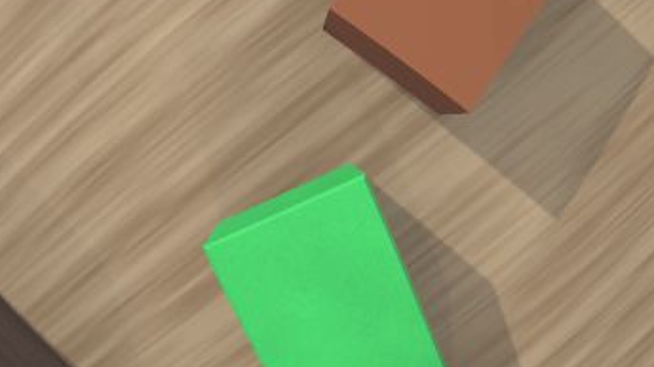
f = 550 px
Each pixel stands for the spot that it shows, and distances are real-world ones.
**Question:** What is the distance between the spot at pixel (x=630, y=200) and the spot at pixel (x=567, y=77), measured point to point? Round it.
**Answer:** Approximately 0.04 m

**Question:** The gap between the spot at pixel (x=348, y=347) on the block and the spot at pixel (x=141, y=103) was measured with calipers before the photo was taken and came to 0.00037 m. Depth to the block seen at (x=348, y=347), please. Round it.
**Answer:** Approximately 0.12 m

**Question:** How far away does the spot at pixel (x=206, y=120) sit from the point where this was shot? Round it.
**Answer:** Approximately 0.15 m

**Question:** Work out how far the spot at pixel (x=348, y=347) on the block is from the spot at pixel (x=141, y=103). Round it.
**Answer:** Roughly 0.09 m. The 0.00037 m figure must have the wrong number or unit.

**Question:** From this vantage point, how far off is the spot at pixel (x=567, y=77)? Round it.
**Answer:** Approximately 0.15 m

